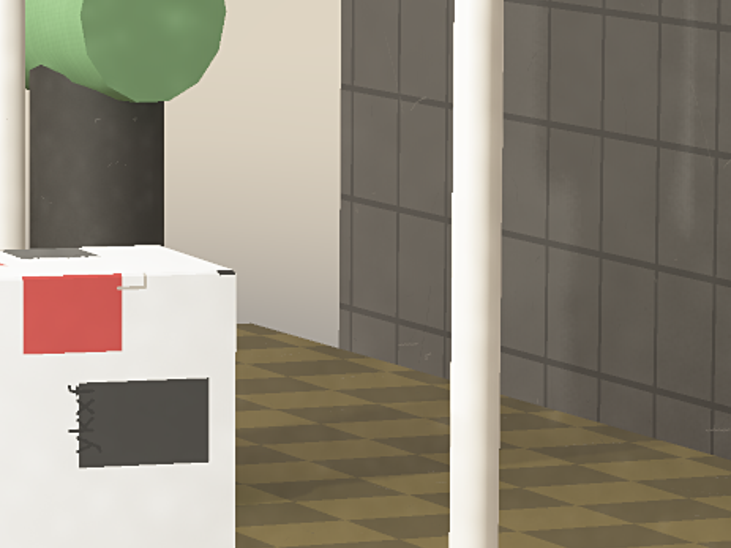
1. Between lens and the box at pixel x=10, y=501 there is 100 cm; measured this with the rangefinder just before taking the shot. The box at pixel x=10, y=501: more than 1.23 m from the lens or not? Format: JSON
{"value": false}
